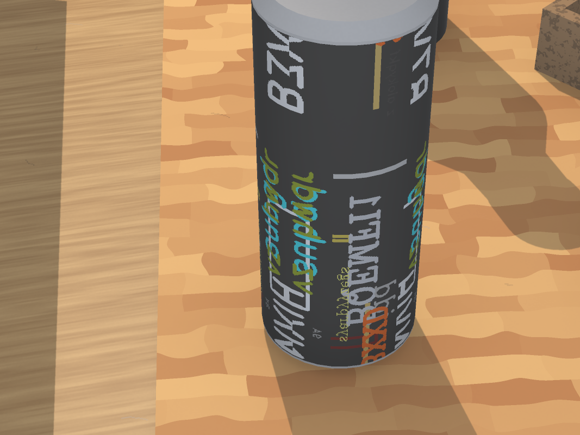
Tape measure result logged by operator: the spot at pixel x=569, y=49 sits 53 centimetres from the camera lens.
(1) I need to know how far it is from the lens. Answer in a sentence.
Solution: The spot at pixel x=569, y=49 sits 53 centimetres from the camera.
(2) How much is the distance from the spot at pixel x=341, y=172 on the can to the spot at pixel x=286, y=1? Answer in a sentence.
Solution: The straight-line distance between the spot at pixel x=341, y=172 on the can and the spot at pixel x=286, y=1 is 5 centimetres.
